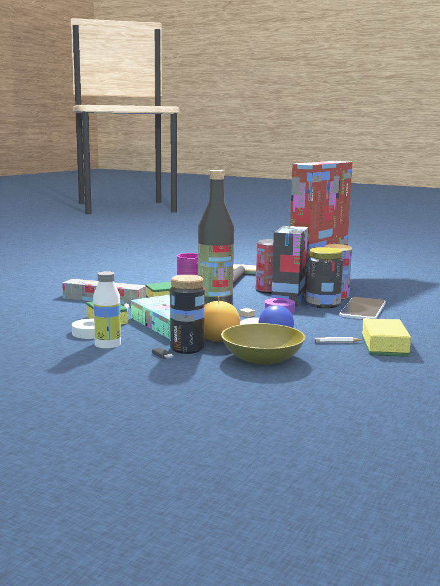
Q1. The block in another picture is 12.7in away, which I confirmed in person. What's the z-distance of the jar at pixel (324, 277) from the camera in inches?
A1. 59.3

